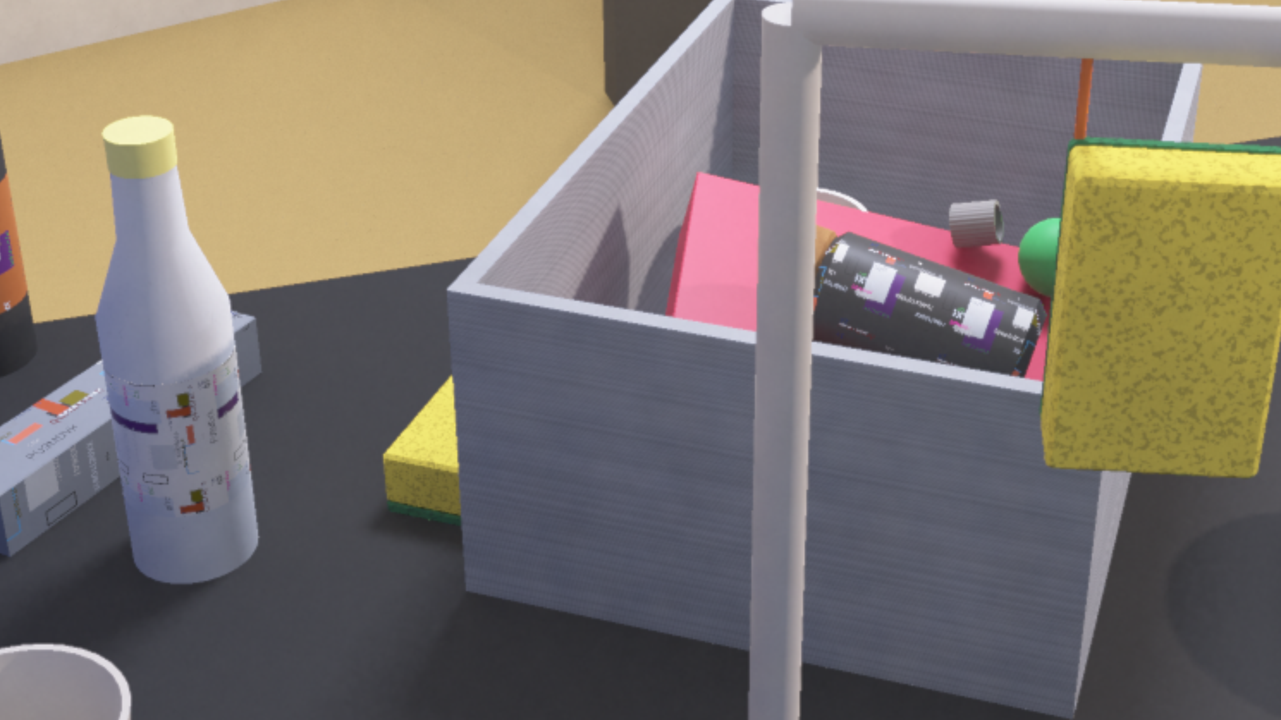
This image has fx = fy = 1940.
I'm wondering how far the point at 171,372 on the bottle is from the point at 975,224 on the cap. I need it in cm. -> 41.4 centimetres.
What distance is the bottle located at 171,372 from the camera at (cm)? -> 89.4 centimetres.
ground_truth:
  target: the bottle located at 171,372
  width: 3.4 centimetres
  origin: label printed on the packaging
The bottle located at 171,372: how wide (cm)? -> 3.4 centimetres.
